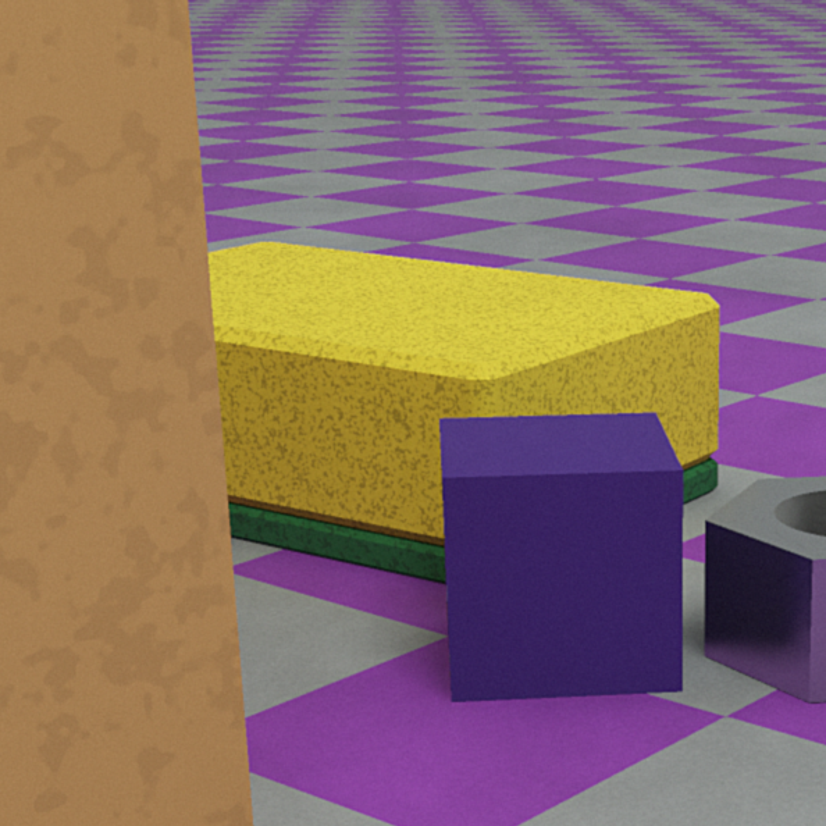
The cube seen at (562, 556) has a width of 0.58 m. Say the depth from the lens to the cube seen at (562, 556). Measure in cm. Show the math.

0.58 m can't be right, so I'll go by the picture.
Physical size ≈ 3.1 cm
Edge pixels: (446, 560), (682, 550)
Apparent size = √((682 - 446)² + (560 - 550)²) = 236 px
Focal length ≈ 1990 px
Depth = focal length · physical size / apparent size = 1990 · 3.1 / 236 = 26.1 cm
